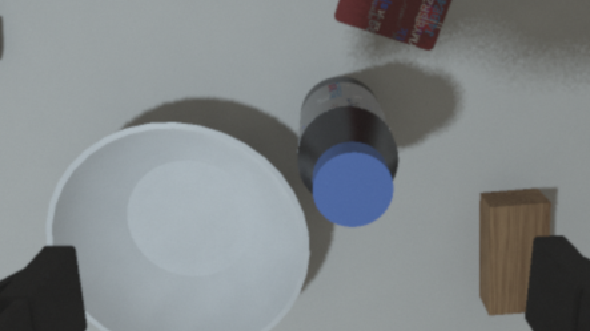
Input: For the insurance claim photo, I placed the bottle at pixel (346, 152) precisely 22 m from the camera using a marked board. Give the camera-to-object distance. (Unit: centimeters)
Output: It looks closer to 22.4 centimetres, so I'd double-check that 22 m.
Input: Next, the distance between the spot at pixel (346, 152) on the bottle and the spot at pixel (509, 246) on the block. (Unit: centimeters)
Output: roughly 15.2 centimetres
